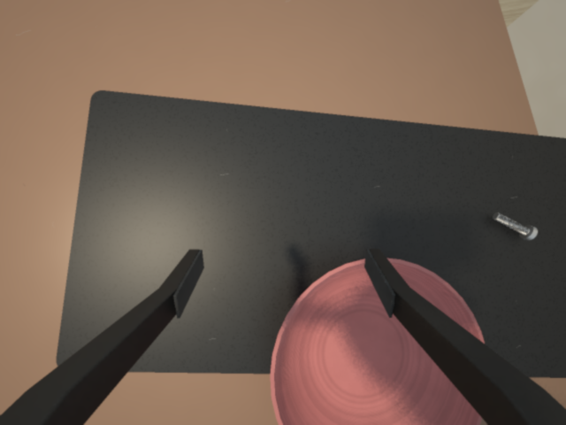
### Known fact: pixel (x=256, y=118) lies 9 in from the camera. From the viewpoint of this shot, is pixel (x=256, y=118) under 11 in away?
yes

